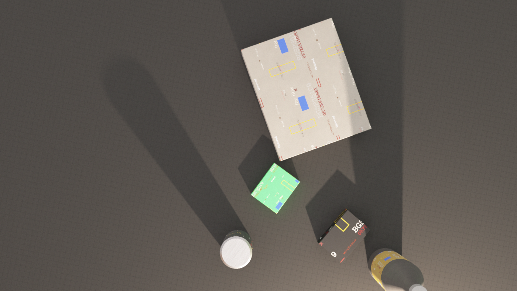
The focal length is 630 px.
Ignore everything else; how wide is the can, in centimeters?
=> 7
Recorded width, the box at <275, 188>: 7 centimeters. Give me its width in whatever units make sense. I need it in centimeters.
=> 7
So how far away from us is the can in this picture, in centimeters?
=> 129
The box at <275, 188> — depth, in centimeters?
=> 139
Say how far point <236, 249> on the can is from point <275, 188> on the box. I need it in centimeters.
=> 18
